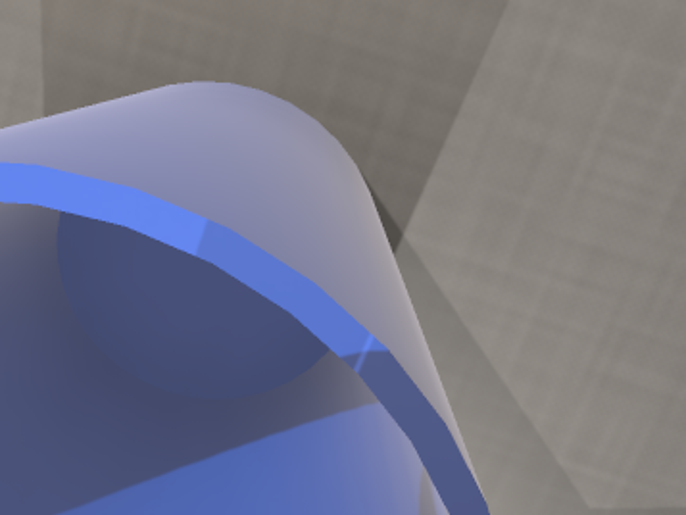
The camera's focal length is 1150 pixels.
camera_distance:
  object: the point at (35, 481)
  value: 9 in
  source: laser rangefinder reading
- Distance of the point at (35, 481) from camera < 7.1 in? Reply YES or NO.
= NO
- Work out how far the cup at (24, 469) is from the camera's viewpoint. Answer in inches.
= 9
